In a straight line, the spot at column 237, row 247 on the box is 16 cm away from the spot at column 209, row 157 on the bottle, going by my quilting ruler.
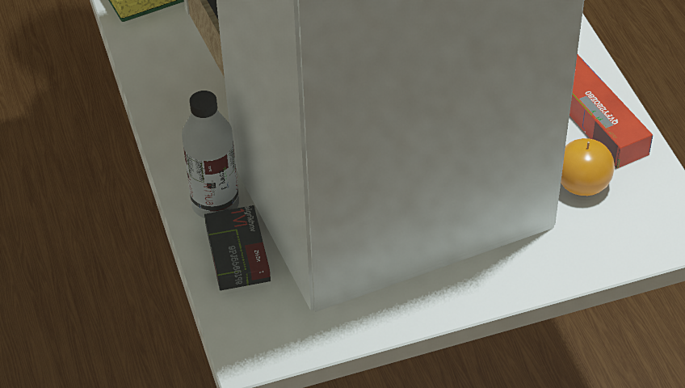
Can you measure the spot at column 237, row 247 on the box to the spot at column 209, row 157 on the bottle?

16 cm

